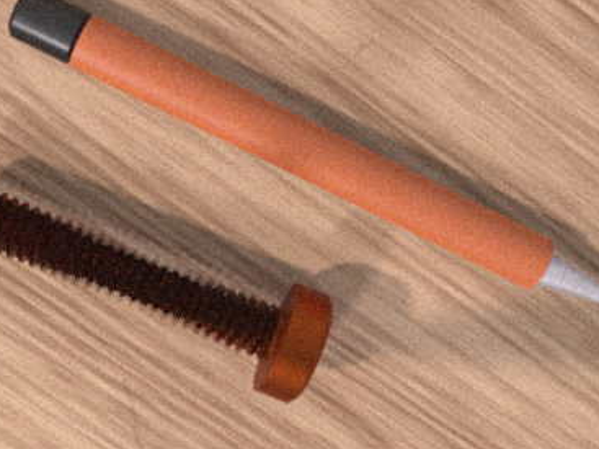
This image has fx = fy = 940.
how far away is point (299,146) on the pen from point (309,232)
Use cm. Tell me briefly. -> Looks like 2.3 centimetres.
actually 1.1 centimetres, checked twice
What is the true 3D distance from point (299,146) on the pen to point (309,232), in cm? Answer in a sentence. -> I get 1.1 centimetres.
